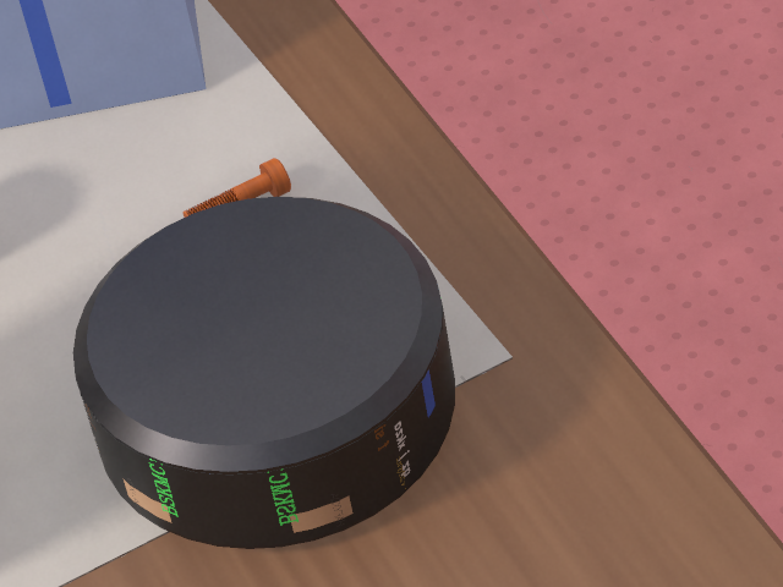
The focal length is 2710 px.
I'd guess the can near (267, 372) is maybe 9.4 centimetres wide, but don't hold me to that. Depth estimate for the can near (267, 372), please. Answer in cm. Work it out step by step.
Actual span ≈ 8.2 cm
Edge pixels: (86, 408), (446, 336)
Span in pixels = √((446 - 86)² + (408 - 336)²) = 367 px
Depth = focal length · actual span / span in pixels = 2710 · 8.2 / 367 = 60.6 cm
